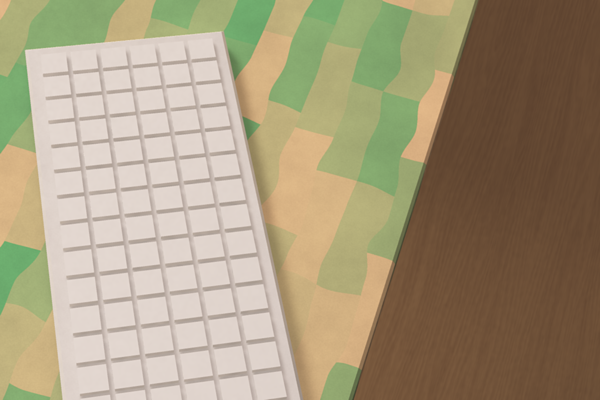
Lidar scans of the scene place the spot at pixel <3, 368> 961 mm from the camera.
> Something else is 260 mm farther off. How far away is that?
1221 mm.
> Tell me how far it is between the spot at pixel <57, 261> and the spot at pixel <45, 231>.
29 mm.
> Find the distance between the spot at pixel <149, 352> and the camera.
953 mm.
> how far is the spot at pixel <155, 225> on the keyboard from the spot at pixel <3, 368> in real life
152 mm.
